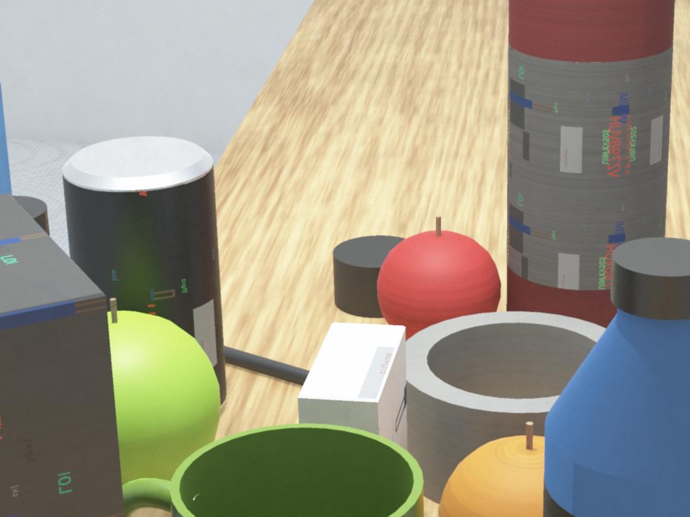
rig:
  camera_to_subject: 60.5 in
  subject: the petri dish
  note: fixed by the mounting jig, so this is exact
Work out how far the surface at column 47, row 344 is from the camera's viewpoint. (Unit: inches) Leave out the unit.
17.5
